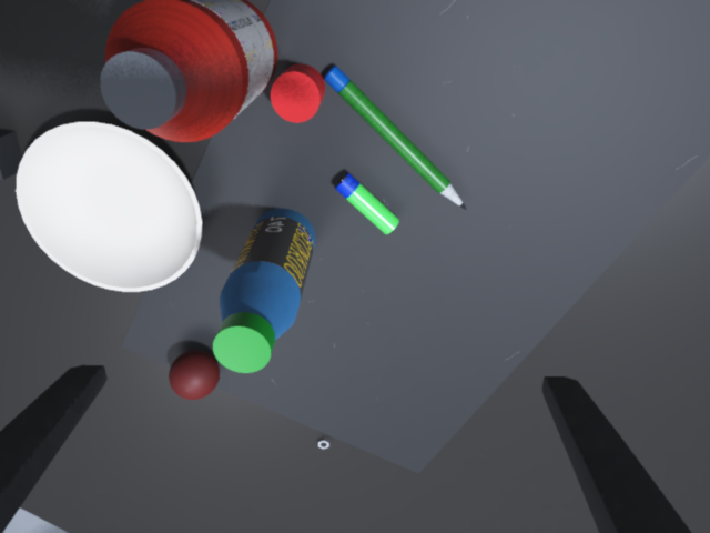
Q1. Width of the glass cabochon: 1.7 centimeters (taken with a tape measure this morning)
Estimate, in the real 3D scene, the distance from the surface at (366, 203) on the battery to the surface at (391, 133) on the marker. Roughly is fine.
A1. 5 centimeters

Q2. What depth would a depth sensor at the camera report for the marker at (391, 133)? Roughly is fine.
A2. 34 centimeters

